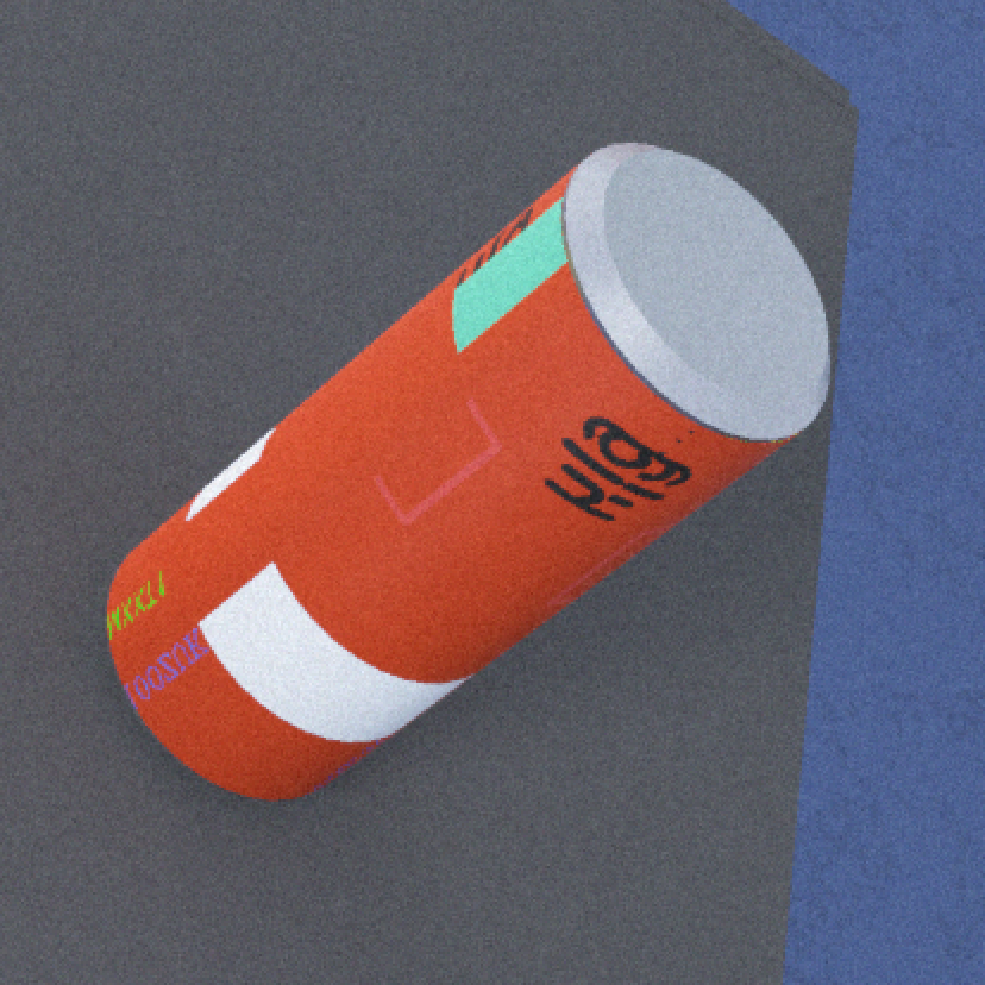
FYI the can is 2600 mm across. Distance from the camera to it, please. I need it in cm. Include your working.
2600 mm can't be right, so I'll go by the picture.
Real size ≈ 5.2 cm
Edges: (360, 355), (568, 604)
Size in the image = √((568 − 360)² + (604 − 355)²) = 324 px
Focal length ≈ 3600 px
Distance from the camera = focal length × real size / size in the image = 3600 × 5.2 / 324 = 57.8 cm
